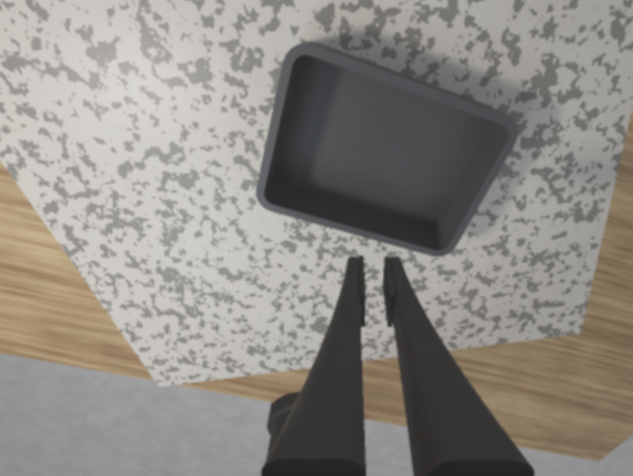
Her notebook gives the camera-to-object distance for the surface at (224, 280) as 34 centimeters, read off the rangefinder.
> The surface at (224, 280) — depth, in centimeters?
34
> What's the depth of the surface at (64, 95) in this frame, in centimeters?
26.2
